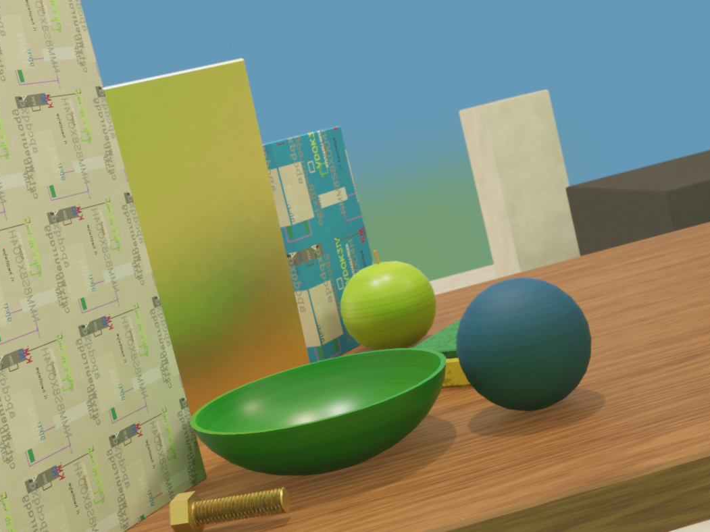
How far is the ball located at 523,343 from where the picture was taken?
554 millimetres.
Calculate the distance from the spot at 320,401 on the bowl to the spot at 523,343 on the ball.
149 millimetres.
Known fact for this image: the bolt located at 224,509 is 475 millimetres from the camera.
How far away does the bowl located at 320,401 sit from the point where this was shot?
606 millimetres.
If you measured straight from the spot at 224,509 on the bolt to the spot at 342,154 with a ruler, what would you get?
407 millimetres.
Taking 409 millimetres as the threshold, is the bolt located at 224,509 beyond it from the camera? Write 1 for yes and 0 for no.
1
